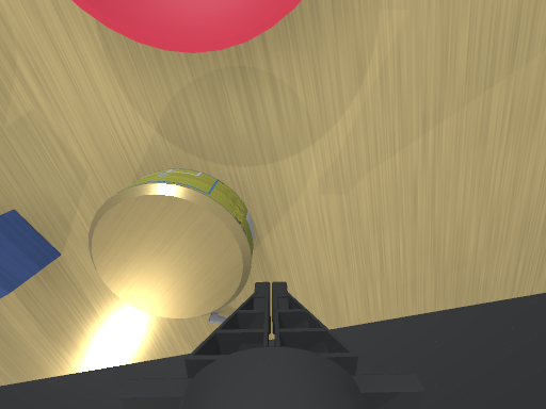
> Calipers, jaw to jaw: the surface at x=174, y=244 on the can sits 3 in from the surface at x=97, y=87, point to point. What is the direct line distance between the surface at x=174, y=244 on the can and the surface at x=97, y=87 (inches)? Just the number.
3
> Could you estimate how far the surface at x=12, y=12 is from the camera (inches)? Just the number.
3.8
